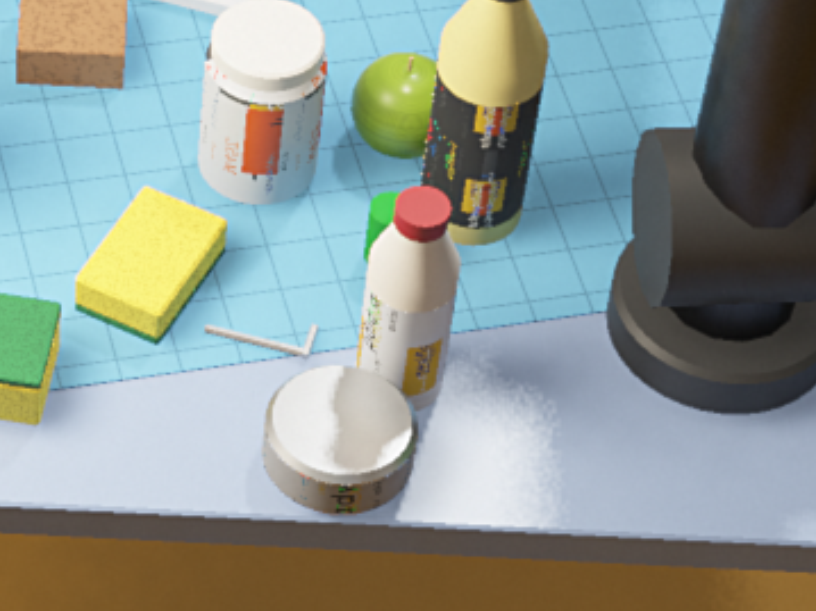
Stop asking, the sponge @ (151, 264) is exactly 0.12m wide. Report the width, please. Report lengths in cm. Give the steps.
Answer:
Actual size = 12.0 cm (as stated)
No estimate is needed, so the answer is 12.0 cm.
